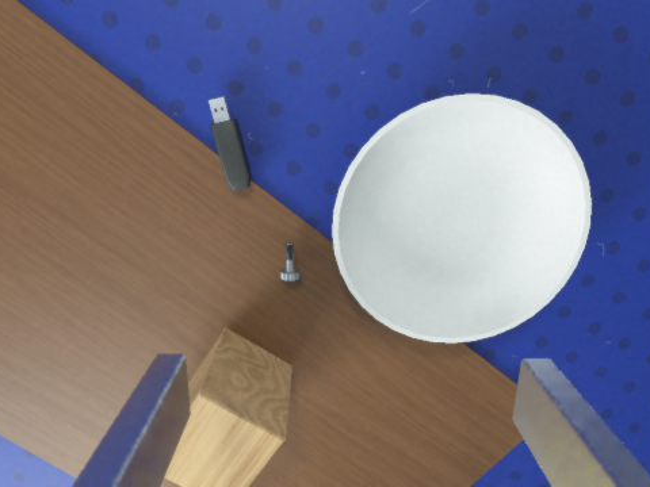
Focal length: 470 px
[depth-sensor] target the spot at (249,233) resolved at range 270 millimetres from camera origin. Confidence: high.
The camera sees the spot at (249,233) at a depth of 270 millimetres.
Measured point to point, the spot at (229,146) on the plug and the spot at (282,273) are 76 millimetres apart.
